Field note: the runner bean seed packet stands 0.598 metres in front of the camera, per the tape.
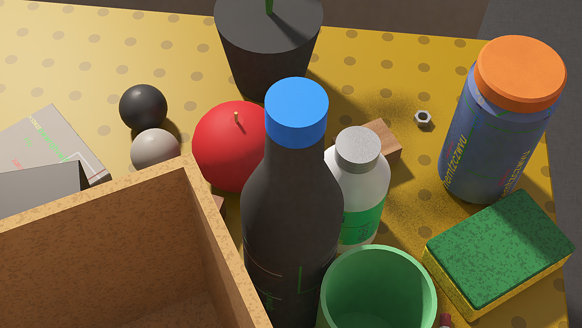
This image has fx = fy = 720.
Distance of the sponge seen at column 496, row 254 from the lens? The sponge seen at column 496, row 254 sits 0.517 metres from the camera.
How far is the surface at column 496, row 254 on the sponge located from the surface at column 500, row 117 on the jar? As the crow flies, the surface at column 496, row 254 on the sponge to the surface at column 500, row 117 on the jar is 0.104 metres.
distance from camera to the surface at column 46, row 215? The surface at column 46, row 215 sits 0.367 metres from the camera.
